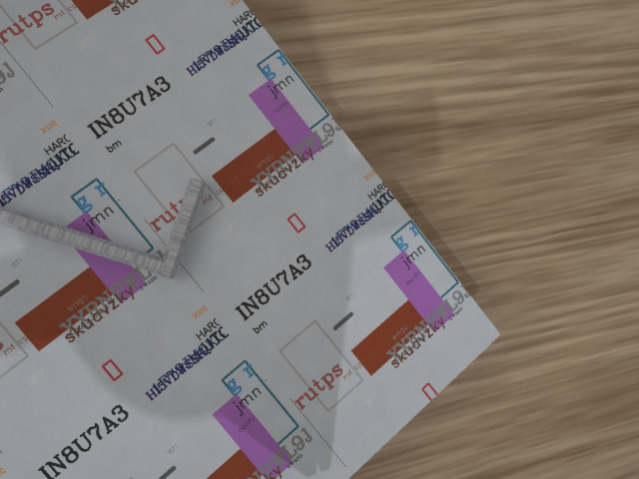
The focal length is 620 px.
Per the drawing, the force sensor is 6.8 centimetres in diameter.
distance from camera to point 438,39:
18.6 centimetres.
